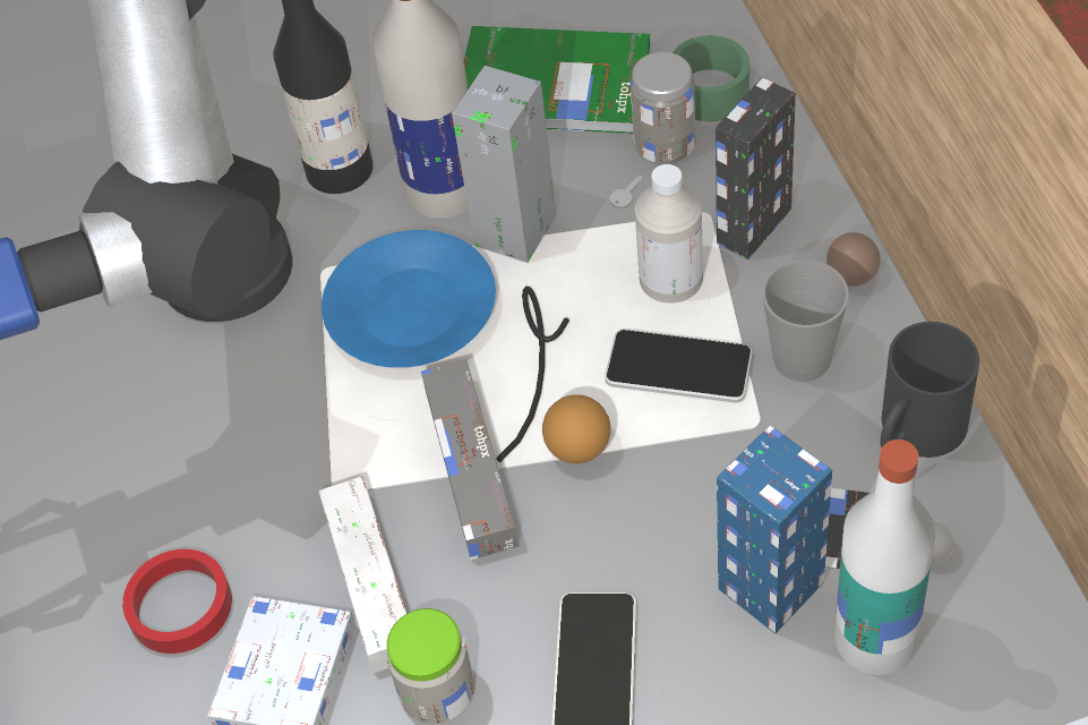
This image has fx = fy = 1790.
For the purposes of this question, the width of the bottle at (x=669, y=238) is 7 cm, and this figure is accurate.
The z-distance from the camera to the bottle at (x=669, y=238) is 193 cm.
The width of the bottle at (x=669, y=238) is 7 cm.
